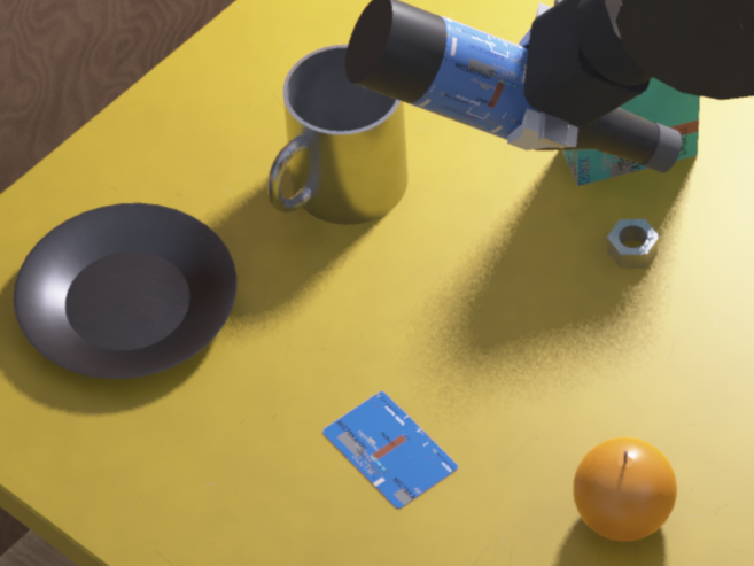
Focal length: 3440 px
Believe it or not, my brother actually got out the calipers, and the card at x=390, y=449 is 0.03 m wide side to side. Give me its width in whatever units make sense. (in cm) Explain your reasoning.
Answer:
Actual size ≈ 3.0 cm, as given
There's nothing to calculate: the width is 3.0 cm.
